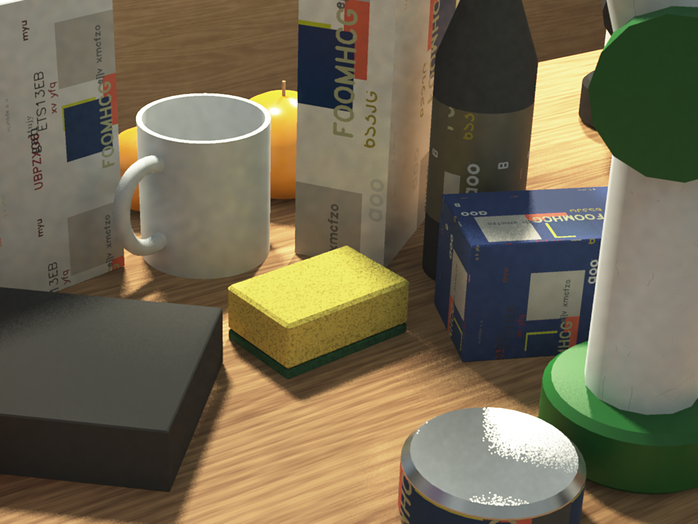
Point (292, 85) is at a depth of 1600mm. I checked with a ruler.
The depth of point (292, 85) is 1600mm.
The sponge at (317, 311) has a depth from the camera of 841mm.
